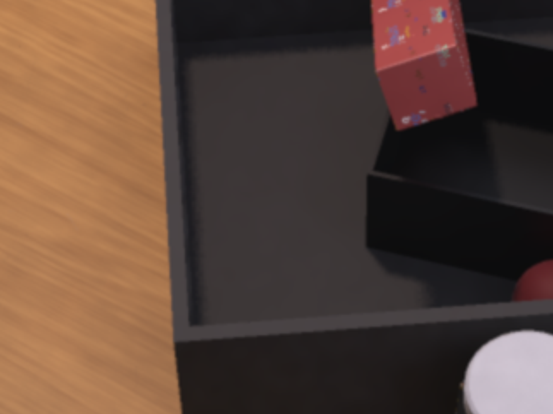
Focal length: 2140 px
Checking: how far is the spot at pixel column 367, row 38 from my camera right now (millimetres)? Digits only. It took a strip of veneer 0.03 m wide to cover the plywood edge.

1359

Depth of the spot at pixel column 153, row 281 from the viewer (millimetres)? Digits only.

1262

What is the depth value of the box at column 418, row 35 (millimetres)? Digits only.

1137

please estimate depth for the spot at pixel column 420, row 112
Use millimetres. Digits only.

1122

